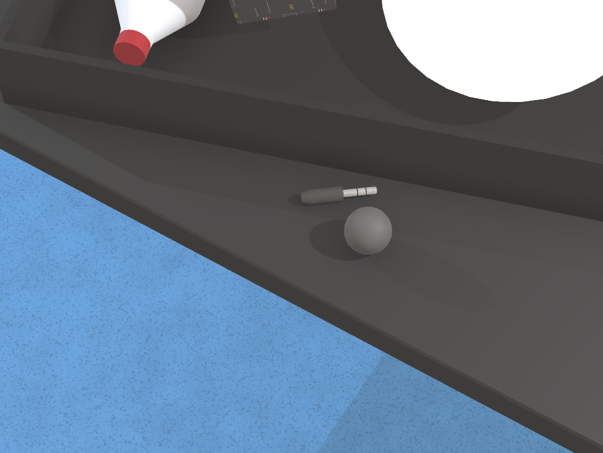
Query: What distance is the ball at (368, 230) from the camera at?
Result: I'd estimate 113 cm.
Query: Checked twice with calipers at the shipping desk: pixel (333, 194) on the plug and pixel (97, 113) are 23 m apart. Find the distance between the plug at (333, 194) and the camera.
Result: Its depth is about 118 cm.
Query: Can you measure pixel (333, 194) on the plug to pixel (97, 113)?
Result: 23 m can't be right. It looks like about 23 cm.
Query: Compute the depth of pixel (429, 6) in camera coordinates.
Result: The depth is 125 cm.
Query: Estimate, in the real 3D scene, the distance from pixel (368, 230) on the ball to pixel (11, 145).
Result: 35 cm or so.
